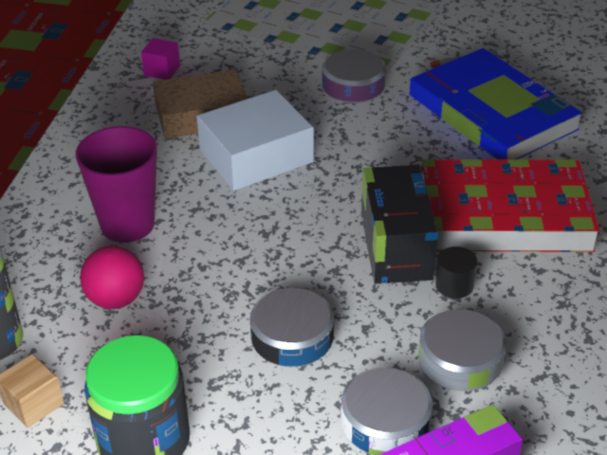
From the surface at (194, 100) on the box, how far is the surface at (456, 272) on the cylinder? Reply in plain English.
The distance is about 43.6 cm.

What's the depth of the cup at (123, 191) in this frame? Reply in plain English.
115.8 cm from the camera.

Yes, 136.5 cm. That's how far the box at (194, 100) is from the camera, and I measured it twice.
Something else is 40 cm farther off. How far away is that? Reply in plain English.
Going by the figure you gave, it's 176.5 cm.

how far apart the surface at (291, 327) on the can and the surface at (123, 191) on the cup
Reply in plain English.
Straight line: 24.4 cm.

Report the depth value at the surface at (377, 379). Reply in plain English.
The camera is 102 cm from the surface at (377, 379).

